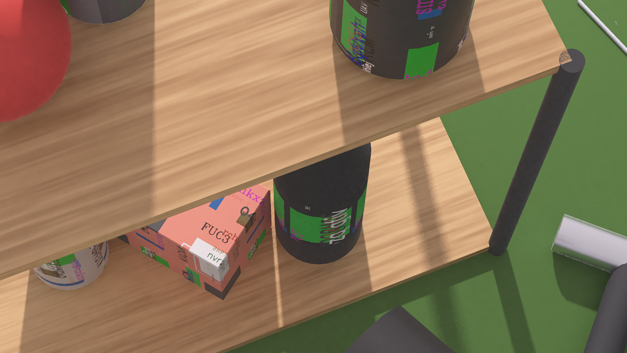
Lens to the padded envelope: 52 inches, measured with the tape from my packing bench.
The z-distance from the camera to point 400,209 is 41.7 inches.
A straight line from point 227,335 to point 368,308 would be 3.9 inches long.
